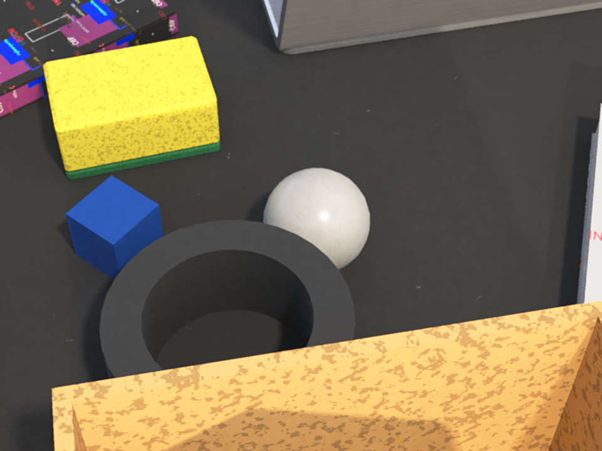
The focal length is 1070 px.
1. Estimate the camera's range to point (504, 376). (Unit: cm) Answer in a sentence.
In camera coordinates, point (504, 376) has a depth of 40.3 cm.
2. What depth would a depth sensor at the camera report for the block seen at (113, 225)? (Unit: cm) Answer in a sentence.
The z-distance from the camera to the block seen at (113, 225) is 52.3 cm.
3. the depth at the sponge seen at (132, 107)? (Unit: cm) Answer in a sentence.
The distance between the lens and the sponge seen at (132, 107) is 56.6 cm.
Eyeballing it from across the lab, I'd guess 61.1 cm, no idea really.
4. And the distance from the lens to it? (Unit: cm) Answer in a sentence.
The sponge seen at (132, 107) is at a depth of 56.6 cm.
